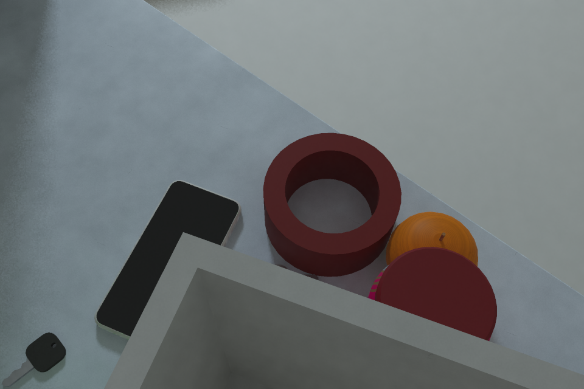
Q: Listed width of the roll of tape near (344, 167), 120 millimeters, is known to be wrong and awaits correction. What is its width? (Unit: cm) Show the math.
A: Depth ≈ 49.1 cm
Edge pixels: (264, 204), (400, 204)
Span in the image = 400 - 264 = 136 px
Focal length ≈ 620 px
True span = depth * span in the image / focal length = 49.1 * 136 / 620 = 10.8 cm
